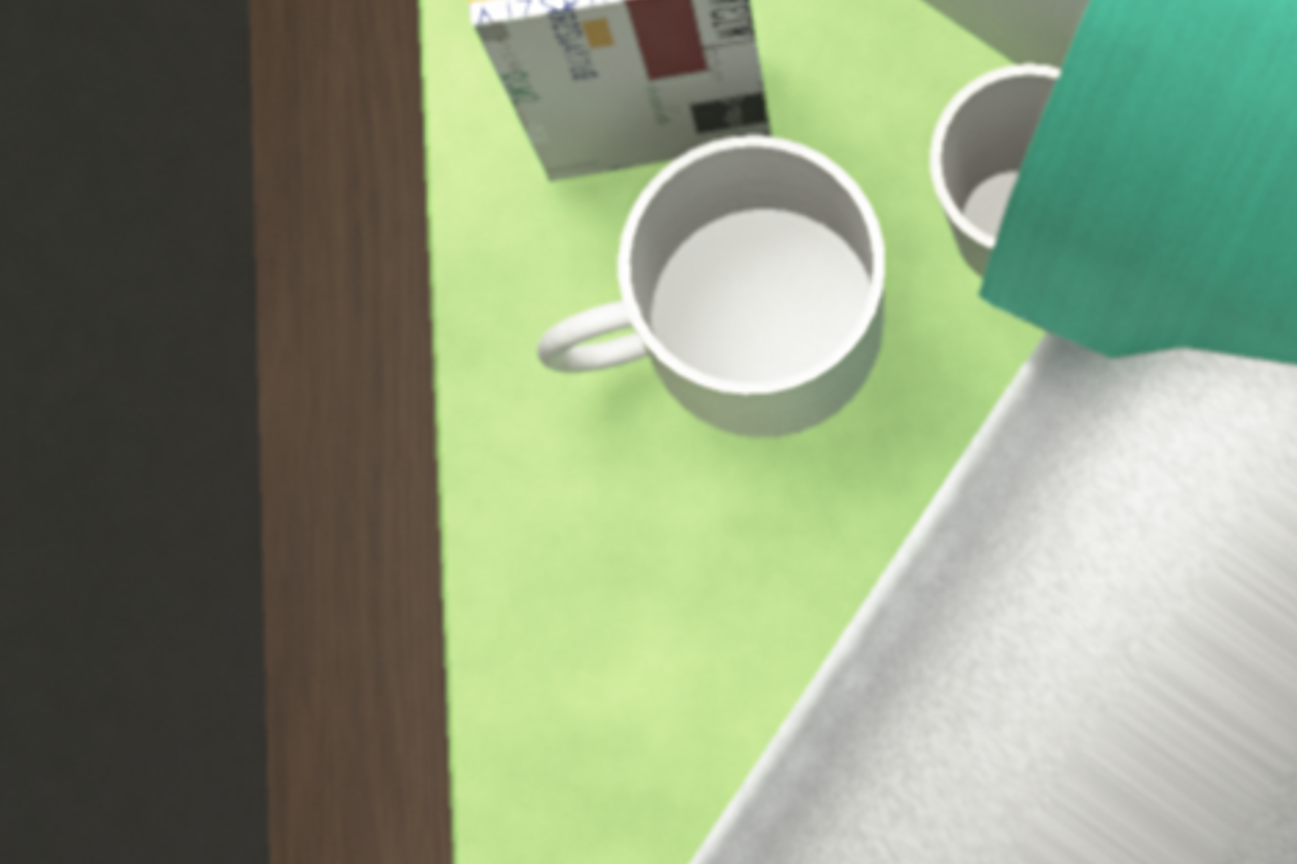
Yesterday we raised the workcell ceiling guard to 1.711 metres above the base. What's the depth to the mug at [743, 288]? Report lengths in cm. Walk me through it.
Physical size ≈ 9.7 cm
Edges: (624, 240), (882, 330)
Size in the image = √((882 − 624)² + (330 − 240)²) = 273 px
Focal length ≈ 2380 px
Depth = focal length × physical size ÷ size in the image = 2380 × 9.7 ÷ 273 = 84.6 cm
